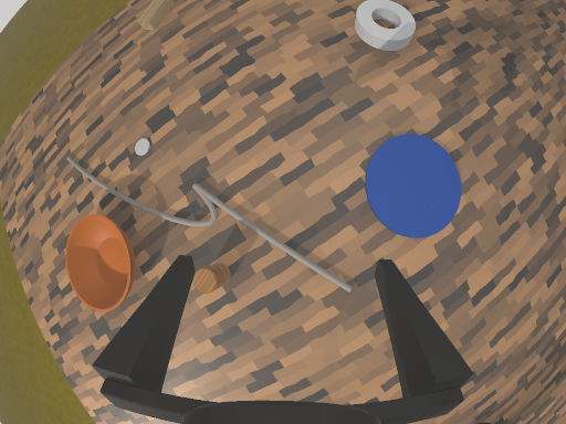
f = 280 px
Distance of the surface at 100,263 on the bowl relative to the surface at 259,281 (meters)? 0.18 m
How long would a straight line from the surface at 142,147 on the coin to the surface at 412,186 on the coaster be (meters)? It's about 0.267 m.
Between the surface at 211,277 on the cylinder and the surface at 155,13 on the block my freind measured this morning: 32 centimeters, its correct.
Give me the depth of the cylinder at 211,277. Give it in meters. 0.203 m.
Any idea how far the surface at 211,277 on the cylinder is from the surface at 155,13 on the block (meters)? I get 0.32 m.
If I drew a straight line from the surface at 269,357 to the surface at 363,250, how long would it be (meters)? 0.13 m
